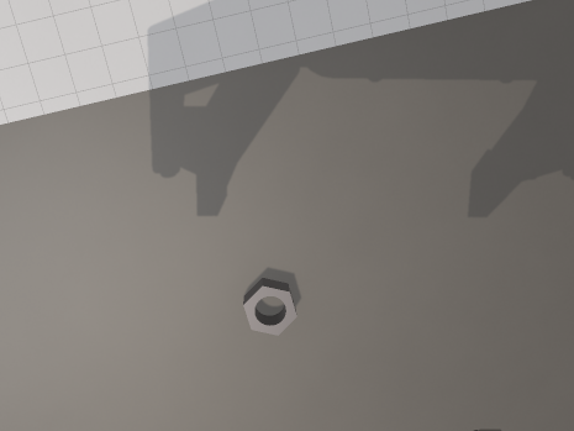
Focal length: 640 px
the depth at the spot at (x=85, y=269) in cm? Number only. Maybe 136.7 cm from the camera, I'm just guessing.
21.6
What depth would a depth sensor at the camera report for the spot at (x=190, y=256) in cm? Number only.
21.7
